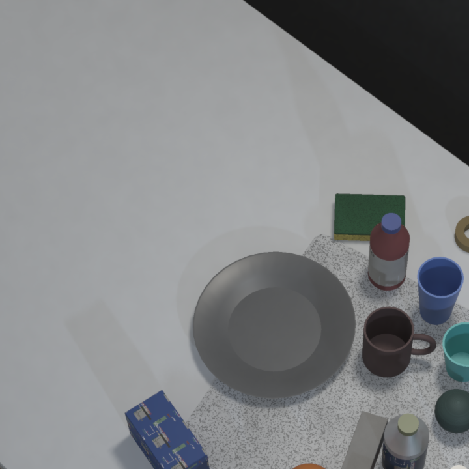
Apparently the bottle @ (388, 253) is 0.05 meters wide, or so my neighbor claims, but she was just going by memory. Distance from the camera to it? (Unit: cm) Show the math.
Real span ≈ 5.9 cm
Endpoints: (369, 250), (408, 253)
Apparent span = √((408 − 369)² + (253 − 250)²) = 39 px
Focal length ≈ 1570 px
Distance from the camera = focal length × real span / apparent span = 1570 × 5.9 / 39 = 237.5 cm
